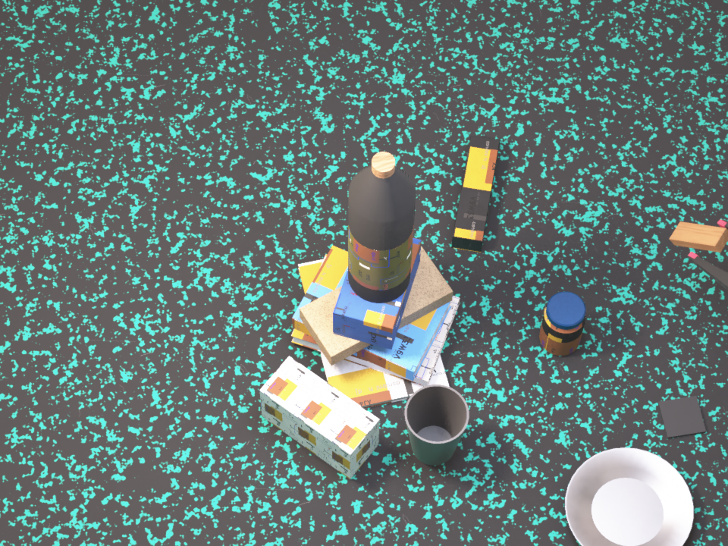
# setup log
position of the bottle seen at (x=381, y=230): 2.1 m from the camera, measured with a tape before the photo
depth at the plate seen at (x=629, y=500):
2.3 m
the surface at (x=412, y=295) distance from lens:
2.3 m
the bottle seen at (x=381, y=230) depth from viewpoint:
2.1 m
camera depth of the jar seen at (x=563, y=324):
2.3 m
